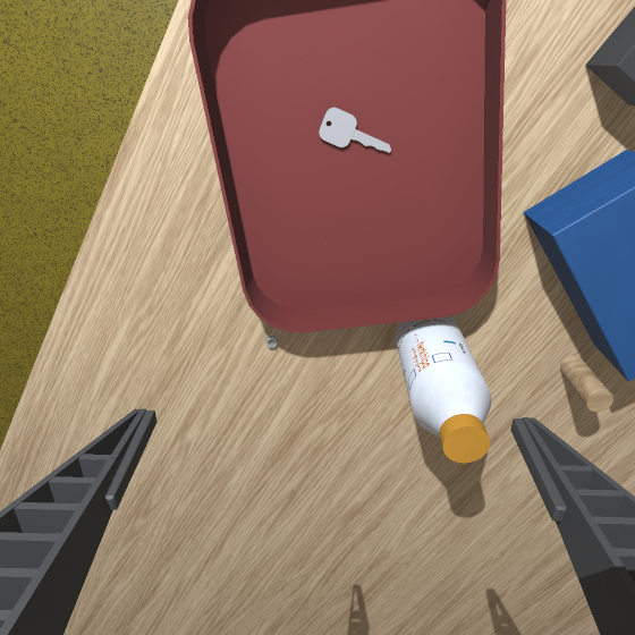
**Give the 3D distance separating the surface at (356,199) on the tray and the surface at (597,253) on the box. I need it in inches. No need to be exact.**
7 inches

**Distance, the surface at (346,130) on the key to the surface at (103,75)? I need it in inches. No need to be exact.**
30 inches

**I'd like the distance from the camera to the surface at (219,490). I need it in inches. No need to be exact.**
22 inches

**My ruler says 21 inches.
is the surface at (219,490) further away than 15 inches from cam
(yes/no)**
yes

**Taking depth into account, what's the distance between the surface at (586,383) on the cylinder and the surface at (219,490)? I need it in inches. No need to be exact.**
14 inches

